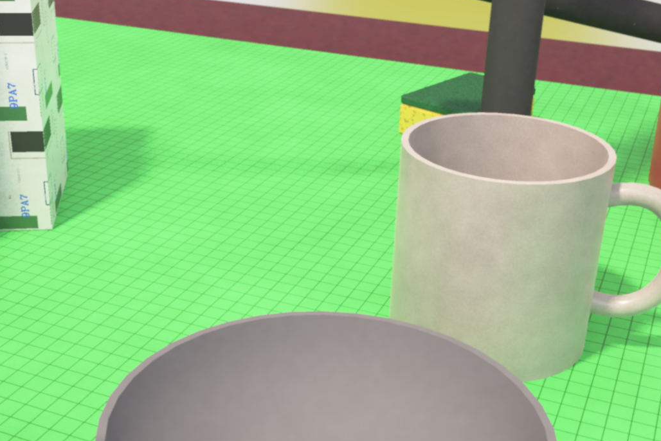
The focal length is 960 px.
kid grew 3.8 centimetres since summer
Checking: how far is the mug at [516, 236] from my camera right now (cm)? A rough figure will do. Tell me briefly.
Somewhere near 38 centimetres.
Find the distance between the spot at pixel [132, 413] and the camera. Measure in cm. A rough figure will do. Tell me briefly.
32 centimetres.
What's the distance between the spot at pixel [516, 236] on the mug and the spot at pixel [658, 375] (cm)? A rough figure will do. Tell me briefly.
Close to 10 centimetres.
